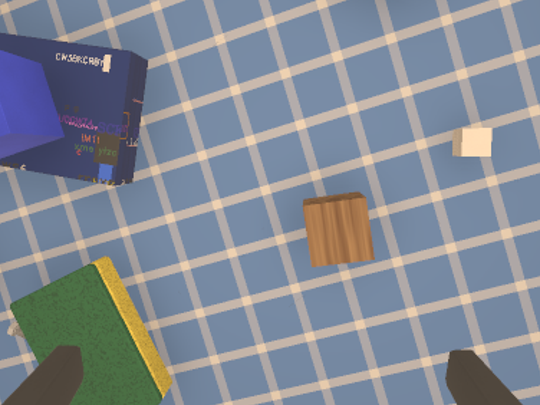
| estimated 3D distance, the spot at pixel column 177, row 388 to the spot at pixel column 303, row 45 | 10.5 inches. |
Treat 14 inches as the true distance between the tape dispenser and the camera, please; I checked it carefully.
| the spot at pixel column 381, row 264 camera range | 11.3 inches. |
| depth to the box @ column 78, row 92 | 10.3 inches. |
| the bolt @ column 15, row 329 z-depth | 12.3 inches. |
